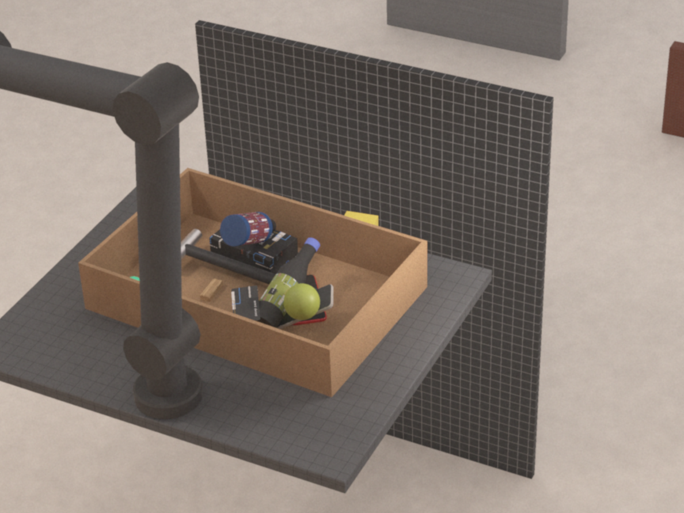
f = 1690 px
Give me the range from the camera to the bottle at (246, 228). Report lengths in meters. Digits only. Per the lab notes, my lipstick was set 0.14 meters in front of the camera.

3.5

